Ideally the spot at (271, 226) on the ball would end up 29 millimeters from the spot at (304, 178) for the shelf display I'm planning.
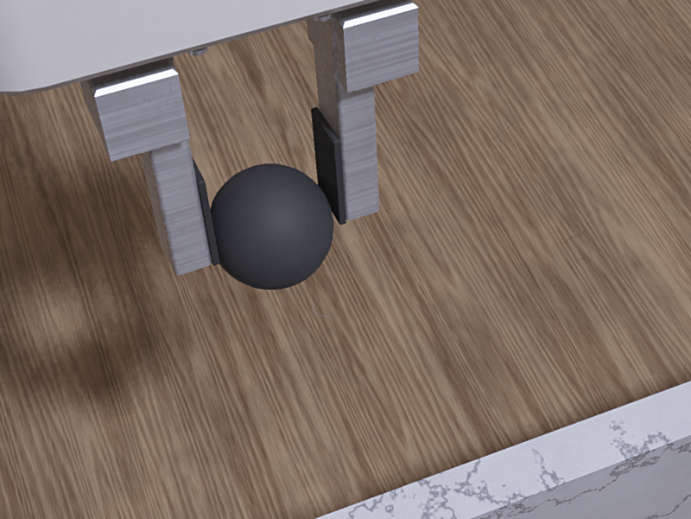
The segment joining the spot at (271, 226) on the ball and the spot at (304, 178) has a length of 21 millimeters.
